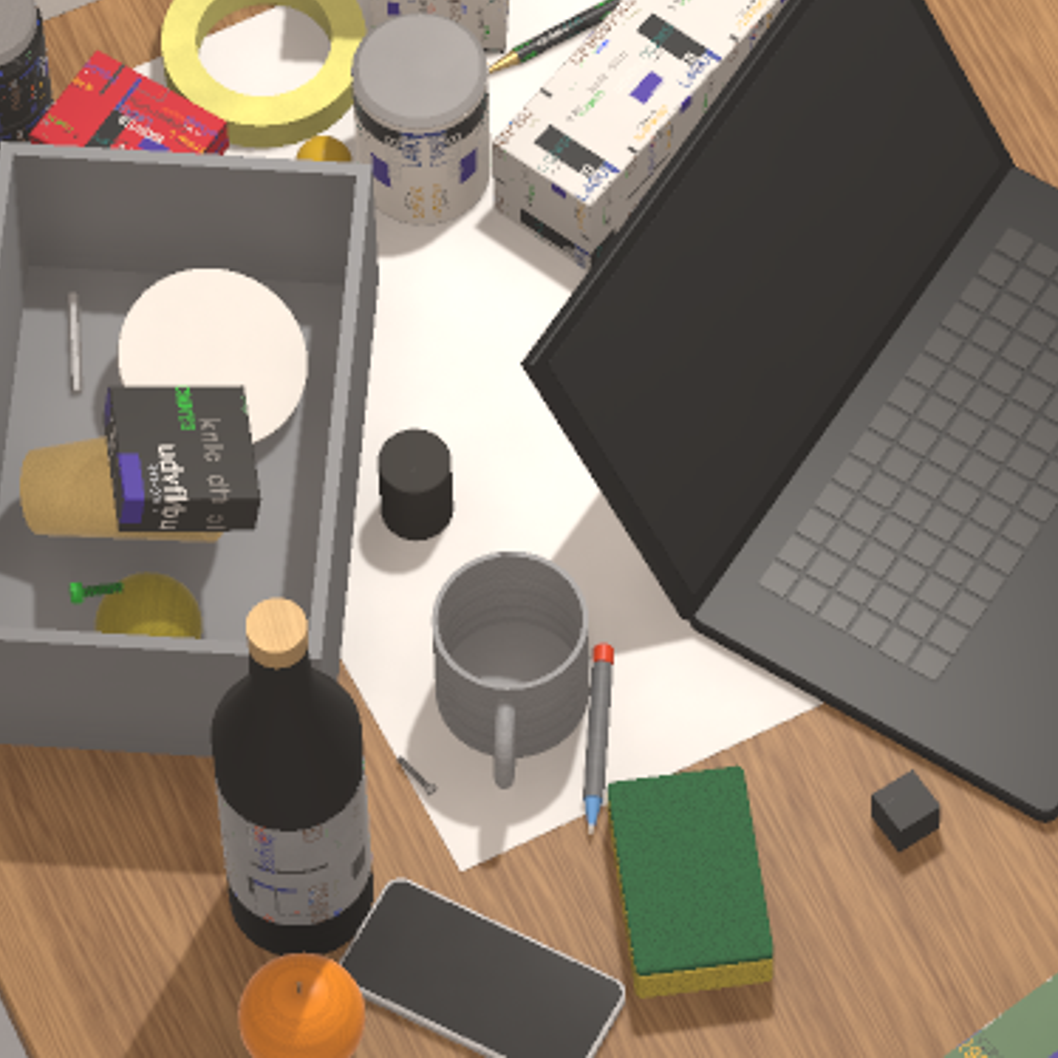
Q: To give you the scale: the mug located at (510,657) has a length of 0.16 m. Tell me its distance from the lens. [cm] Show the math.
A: True span ≈ 16.0 cm, as given
Endpoints: (510, 553), (510, 785)
Span in the image = 785 - 553 = 232 px
Focal length ≈ 7410 px
Distance = focal length · true span / span in the image = 7410 · 16.0 / 232 = 511.0 cm
